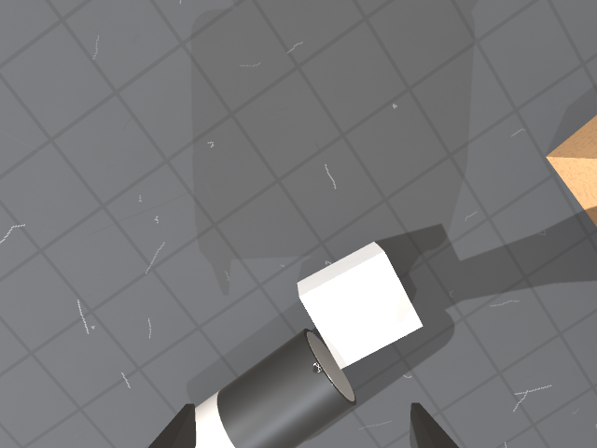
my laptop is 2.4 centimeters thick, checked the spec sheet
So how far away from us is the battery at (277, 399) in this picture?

It's roughly 15.6 centimeters from the lens.

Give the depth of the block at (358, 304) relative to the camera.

Estimated at 16.6 centimeters.

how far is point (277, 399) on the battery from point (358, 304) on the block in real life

roughly 4.4 centimeters

